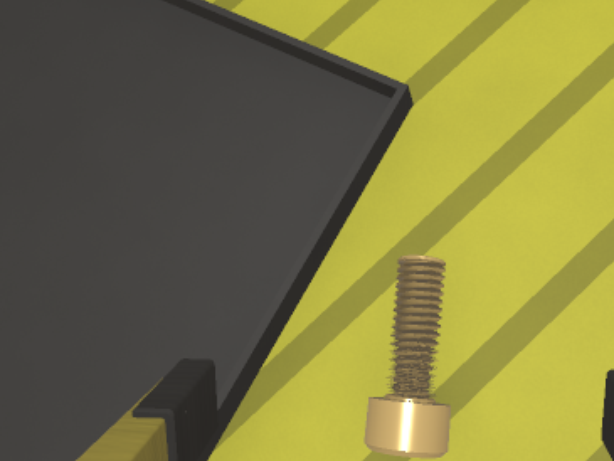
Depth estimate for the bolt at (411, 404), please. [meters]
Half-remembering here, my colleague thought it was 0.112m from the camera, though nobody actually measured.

That's 0.116m.

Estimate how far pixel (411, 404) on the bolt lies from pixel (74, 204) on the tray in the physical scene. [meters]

approx 0.115m

